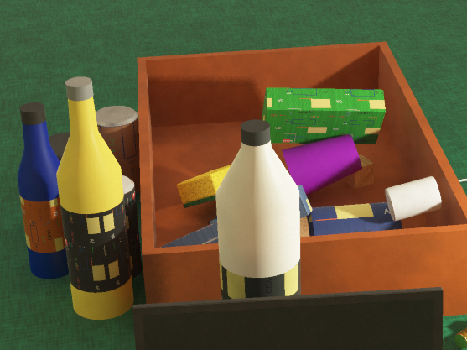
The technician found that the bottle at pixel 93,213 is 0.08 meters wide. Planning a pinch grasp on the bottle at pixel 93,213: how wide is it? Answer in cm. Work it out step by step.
Actual size ≈ 8.0 cm (as stated)
Answer: 8.0 cm
